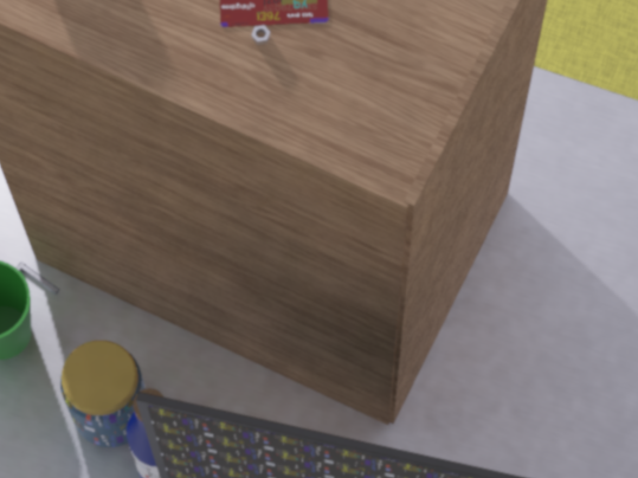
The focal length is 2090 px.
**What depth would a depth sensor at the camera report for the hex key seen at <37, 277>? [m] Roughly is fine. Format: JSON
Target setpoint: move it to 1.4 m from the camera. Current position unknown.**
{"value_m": 2.2}

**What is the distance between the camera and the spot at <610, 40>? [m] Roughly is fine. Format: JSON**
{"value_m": 3}

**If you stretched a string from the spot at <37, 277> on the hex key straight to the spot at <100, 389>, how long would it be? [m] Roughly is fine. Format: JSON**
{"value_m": 0.2}

